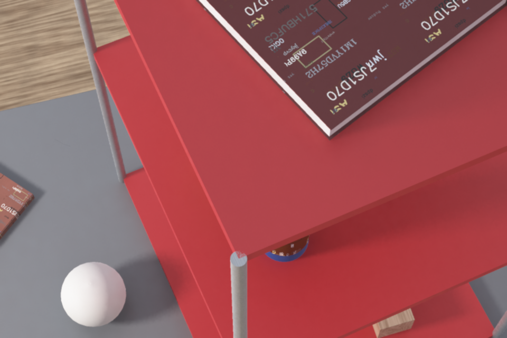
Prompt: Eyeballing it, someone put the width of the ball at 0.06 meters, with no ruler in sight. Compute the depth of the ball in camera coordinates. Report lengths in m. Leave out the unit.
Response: 1.24

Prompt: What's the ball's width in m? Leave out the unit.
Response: 0.07

